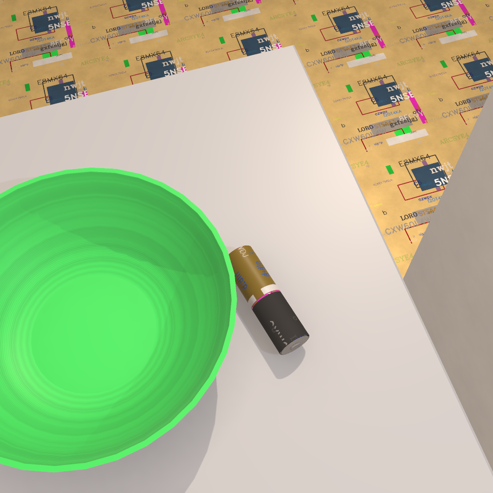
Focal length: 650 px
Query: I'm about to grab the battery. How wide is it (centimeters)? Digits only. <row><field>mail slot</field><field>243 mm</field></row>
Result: 2
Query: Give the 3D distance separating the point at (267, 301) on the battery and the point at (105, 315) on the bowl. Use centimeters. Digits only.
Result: 10.3
